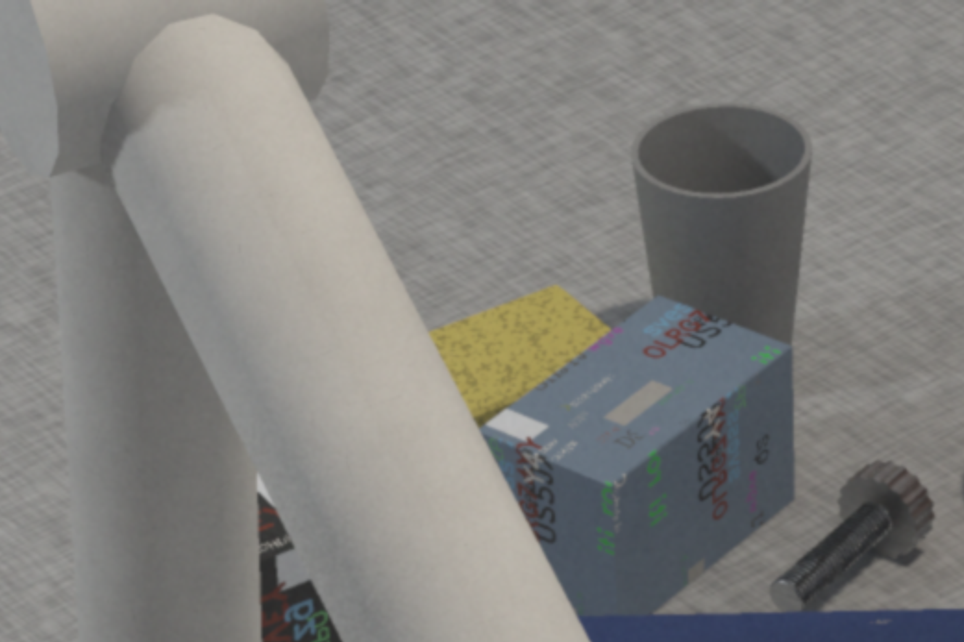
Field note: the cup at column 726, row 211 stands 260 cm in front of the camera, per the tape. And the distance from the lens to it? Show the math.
Distance = 260.0 cm (your figure)
So the depth is 260.0 cm.
